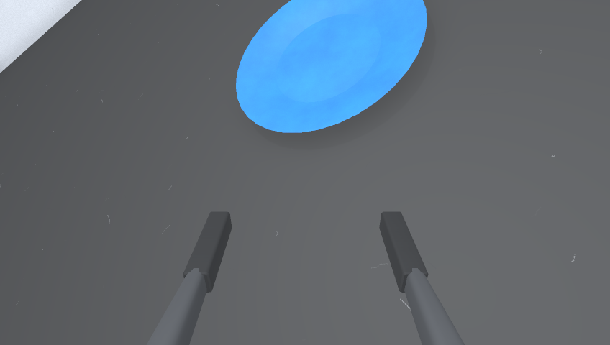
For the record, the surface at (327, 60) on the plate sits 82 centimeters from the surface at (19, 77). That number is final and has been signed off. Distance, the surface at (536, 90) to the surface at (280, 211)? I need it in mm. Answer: Approximately 201 millimeters
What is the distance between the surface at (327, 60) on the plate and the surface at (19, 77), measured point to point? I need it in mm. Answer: 820 millimeters
